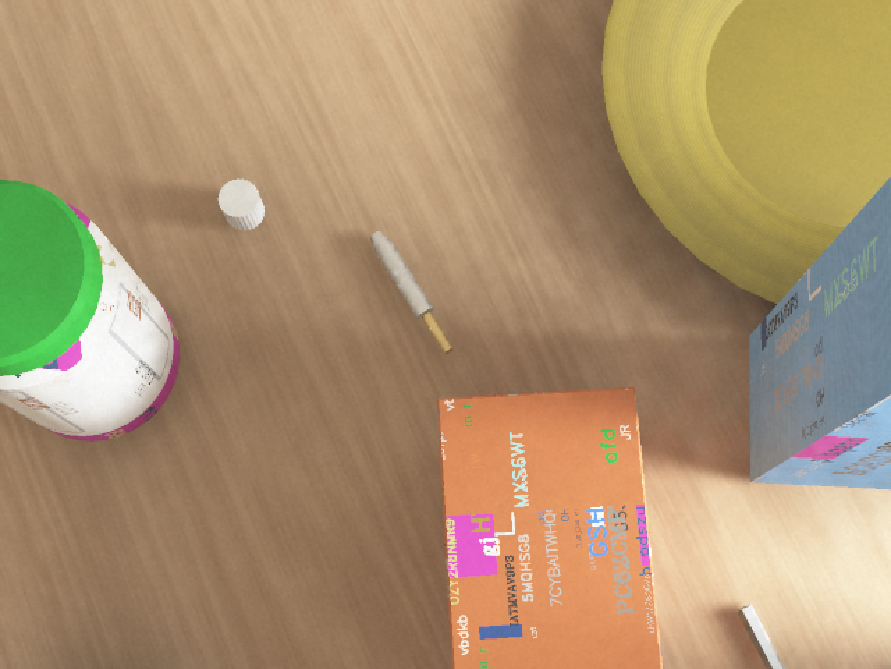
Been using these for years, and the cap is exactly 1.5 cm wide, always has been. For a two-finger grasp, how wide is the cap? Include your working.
Actual span = 1.5 cm (given)
Answer: 1.5 cm
